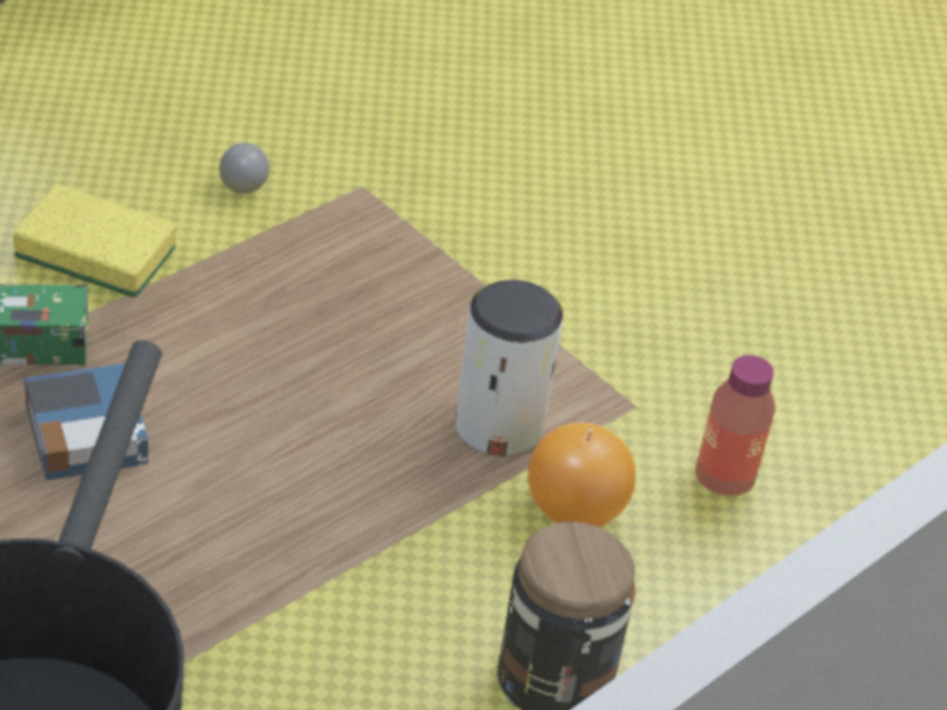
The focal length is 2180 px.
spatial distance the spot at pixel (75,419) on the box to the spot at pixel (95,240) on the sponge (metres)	0.2
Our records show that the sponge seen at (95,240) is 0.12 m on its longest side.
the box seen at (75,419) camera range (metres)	1.6
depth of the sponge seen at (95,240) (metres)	1.76
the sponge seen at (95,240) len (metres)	0.12
